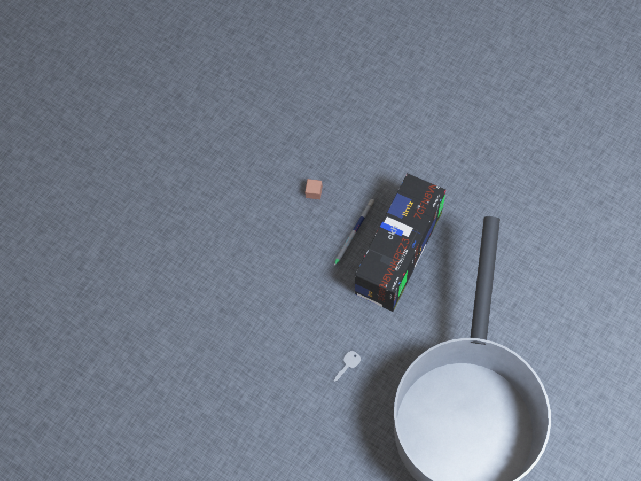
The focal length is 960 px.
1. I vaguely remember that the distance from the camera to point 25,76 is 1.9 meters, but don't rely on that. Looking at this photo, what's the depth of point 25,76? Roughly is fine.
Point 25,76 has a depth from the camera of 1.6 meters.
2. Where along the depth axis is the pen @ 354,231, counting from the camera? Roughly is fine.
Seen from the camera, the pen @ 354,231 lies at a depth of 1.4 meters.
